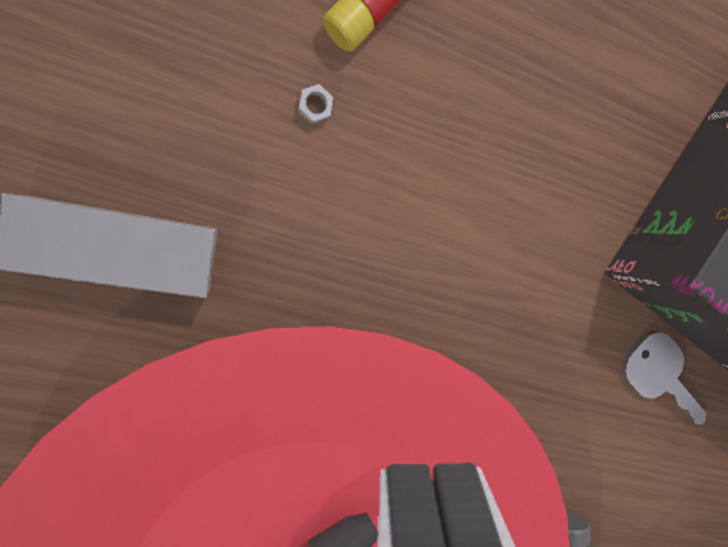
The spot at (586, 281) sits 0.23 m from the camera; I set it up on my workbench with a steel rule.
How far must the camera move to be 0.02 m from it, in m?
0.21 m
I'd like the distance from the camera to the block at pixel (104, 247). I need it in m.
0.169 m
